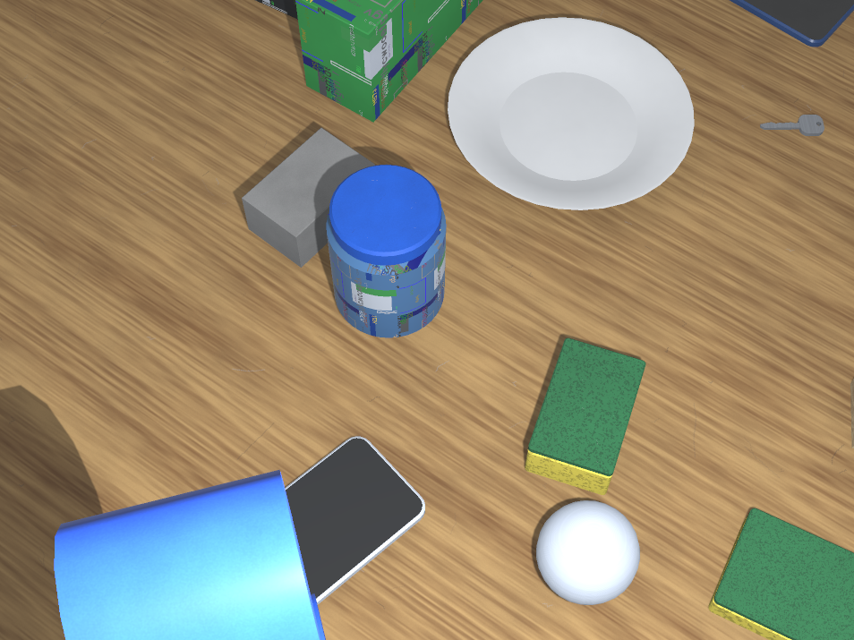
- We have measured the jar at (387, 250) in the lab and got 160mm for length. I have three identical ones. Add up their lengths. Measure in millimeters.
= 480
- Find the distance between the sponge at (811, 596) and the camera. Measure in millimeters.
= 996
